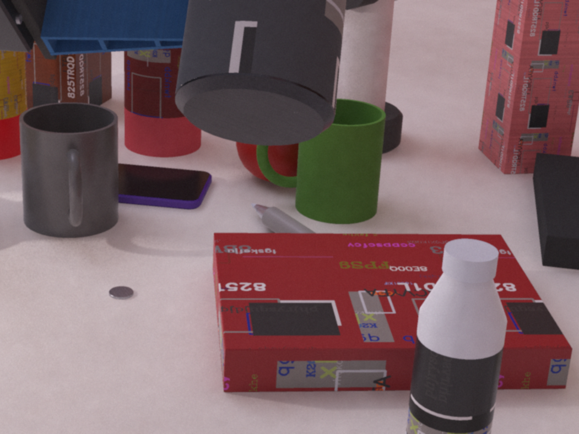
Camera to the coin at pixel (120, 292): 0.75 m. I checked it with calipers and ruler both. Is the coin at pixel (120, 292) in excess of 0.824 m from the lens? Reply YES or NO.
NO

